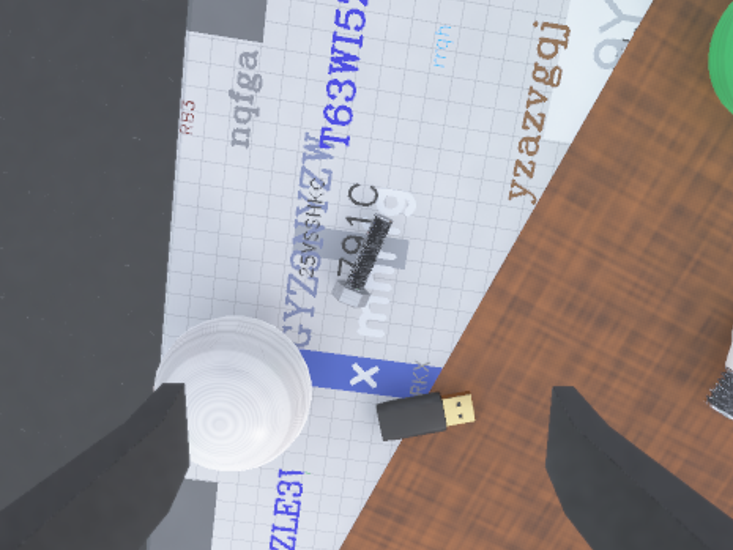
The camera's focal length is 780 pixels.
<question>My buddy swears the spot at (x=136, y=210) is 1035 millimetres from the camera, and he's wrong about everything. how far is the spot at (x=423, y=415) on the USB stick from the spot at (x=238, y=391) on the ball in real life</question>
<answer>around 85 millimetres</answer>
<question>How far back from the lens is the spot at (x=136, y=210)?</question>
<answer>around 956 millimetres</answer>
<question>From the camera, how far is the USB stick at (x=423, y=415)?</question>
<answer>around 311 millimetres</answer>
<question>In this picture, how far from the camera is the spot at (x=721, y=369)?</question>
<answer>around 315 millimetres</answer>
